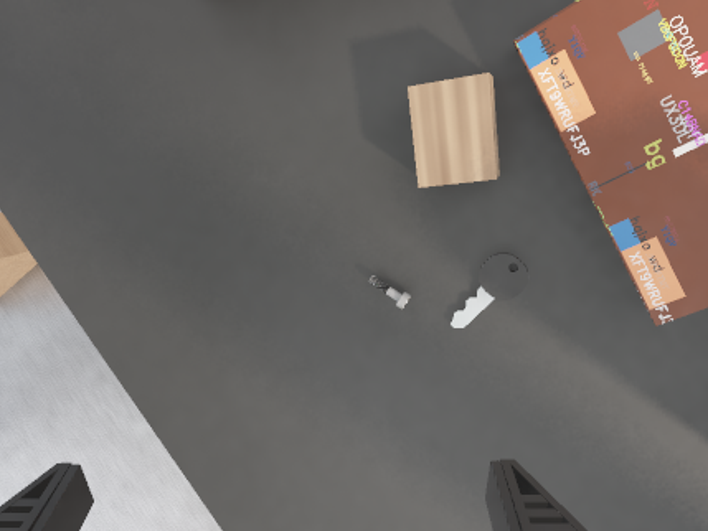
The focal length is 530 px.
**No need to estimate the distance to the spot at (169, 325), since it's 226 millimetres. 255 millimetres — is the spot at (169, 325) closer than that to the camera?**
yep

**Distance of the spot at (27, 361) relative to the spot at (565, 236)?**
approx. 1245 millimetres

